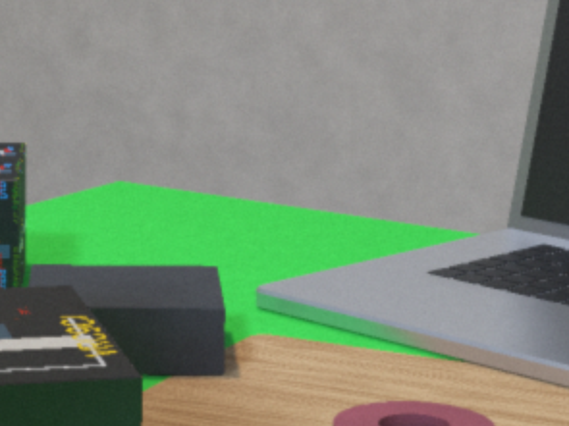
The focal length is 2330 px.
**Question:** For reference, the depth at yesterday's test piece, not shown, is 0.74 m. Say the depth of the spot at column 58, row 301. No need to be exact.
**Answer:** Roughly 1.07 m

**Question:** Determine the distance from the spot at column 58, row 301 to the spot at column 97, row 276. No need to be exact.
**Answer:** Roughly 0.15 m

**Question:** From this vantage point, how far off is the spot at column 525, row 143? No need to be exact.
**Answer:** Roughly 1.47 m

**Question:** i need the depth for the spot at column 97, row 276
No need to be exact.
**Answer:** Roughly 1.22 m

